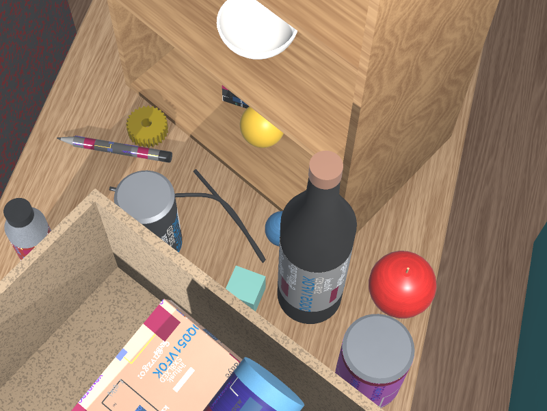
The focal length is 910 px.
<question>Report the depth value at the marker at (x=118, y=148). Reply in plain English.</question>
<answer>The scene depth at the marker at (x=118, y=148) is 114.4 centimetres.</answer>
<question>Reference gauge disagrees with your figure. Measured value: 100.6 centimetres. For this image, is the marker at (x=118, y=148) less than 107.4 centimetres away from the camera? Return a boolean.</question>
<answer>true</answer>
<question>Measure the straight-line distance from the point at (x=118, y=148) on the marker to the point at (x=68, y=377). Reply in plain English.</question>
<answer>The 3D distance between the point at (x=118, y=148) on the marker and the point at (x=68, y=377) comes to 25.9 centimetres.</answer>
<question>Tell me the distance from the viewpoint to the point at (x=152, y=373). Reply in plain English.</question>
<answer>The scene depth at the point at (x=152, y=373) is 76.2 centimetres.</answer>
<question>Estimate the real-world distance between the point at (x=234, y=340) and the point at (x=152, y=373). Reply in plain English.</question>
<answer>As the crow flies, the point at (x=234, y=340) to the point at (x=152, y=373) is 11.2 centimetres.</answer>
